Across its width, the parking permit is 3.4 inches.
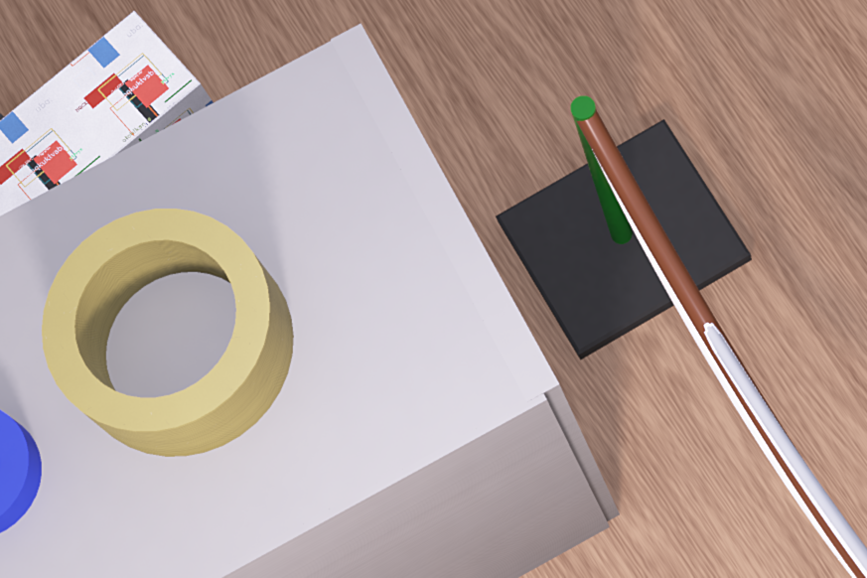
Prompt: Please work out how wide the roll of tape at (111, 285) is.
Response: 4.6 inches

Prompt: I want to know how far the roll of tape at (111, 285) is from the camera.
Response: 44.3 inches

